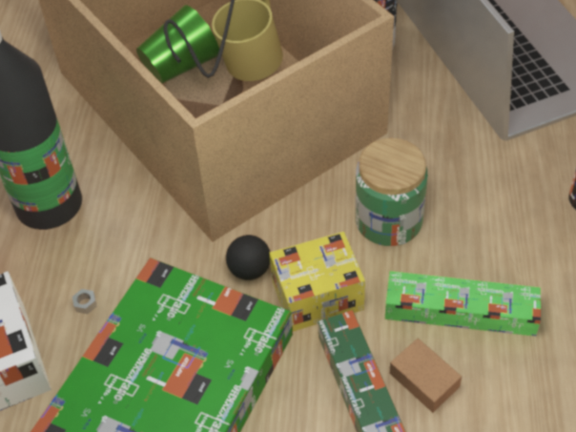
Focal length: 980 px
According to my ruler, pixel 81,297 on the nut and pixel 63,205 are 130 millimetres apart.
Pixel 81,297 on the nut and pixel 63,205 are 130 millimetres apart.
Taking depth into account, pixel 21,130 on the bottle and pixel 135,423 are 363 millimetres apart.
